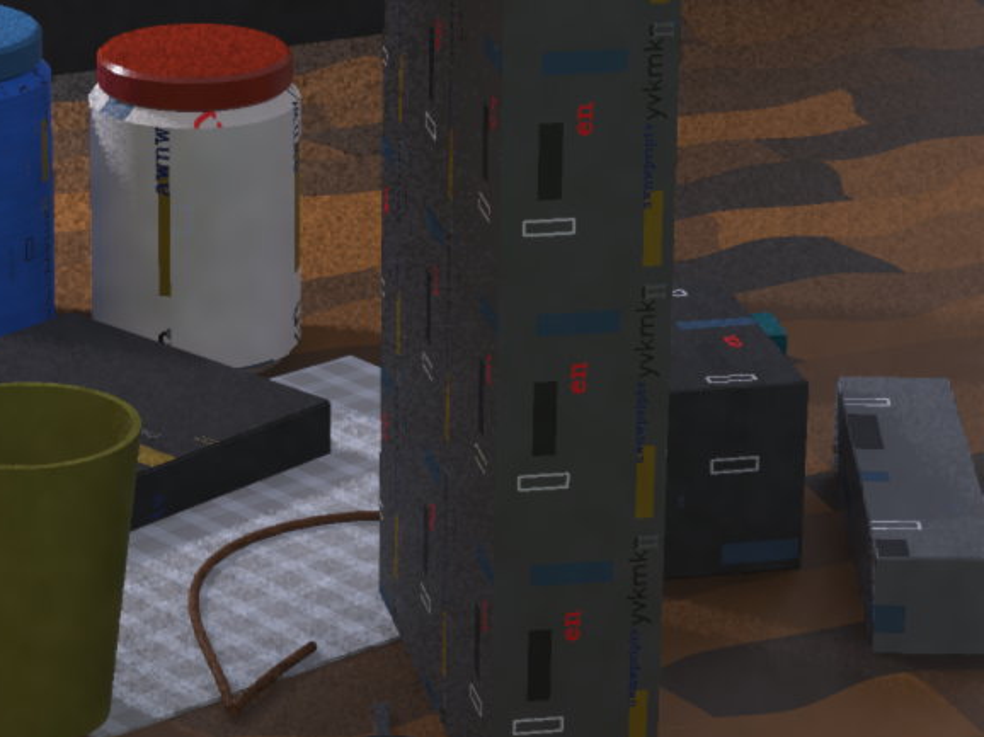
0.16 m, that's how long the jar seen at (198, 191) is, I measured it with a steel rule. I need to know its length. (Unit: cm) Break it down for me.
Physical size = 16.0 cm (given)
No estimate is needed, so the answer is 16.0 cm.
